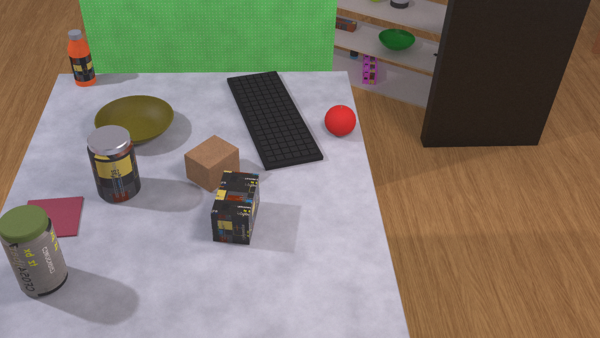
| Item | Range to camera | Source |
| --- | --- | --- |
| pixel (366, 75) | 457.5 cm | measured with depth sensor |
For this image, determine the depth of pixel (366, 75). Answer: 457.5 cm
